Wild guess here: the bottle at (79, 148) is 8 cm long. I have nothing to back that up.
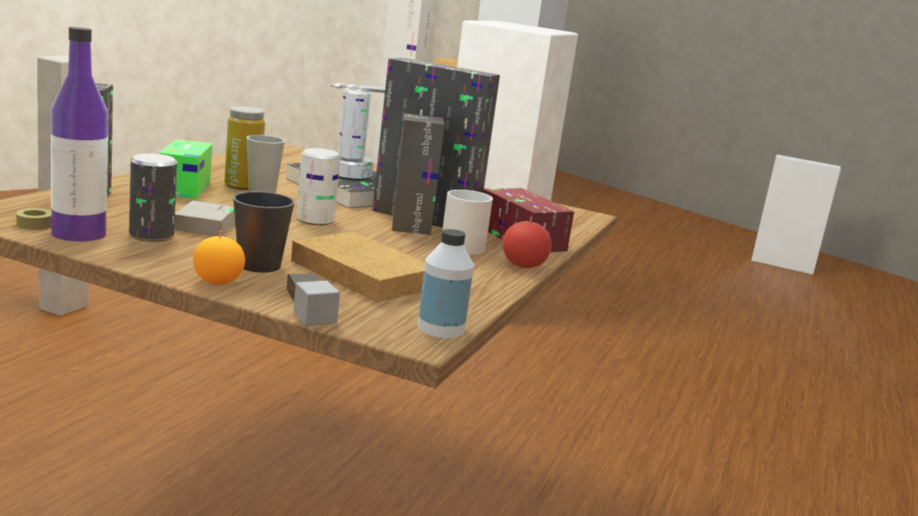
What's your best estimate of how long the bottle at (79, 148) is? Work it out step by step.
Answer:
Distance ≈ 129.1 cm
Edges: (79, 27), (79, 241)
Size in the image = 241 - 27 = 214 px
Focal length ≈ 910 px
Physical size = distance × size in the image / focal length = 129.1 × 214 / 910 = 30.4 cm
